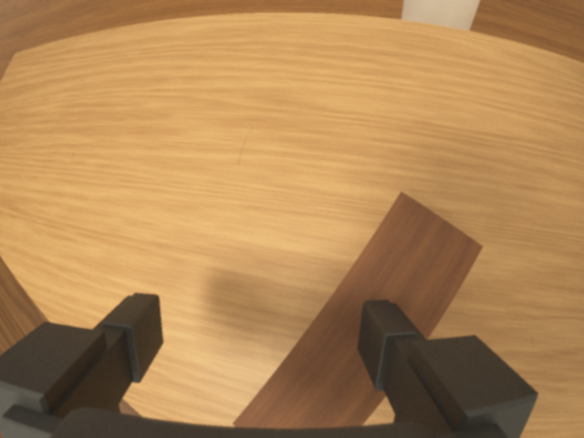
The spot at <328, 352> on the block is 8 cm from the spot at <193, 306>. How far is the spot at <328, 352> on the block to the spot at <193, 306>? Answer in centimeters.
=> 8 cm
